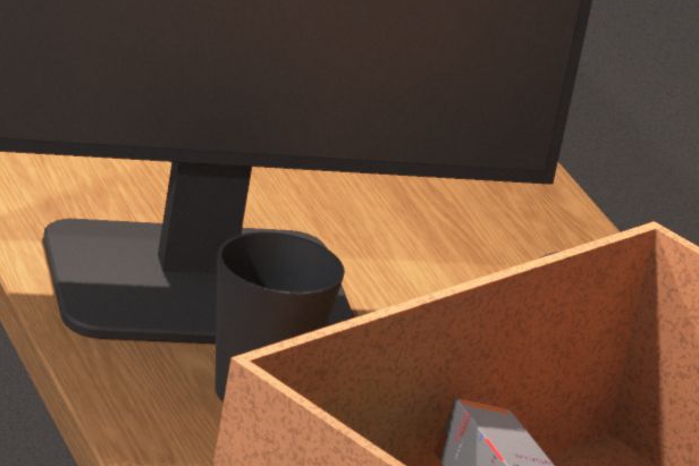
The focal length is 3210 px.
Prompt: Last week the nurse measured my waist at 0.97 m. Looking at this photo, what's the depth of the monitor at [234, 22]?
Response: 2.29 m

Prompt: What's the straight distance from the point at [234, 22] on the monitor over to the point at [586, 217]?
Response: 0.44 m

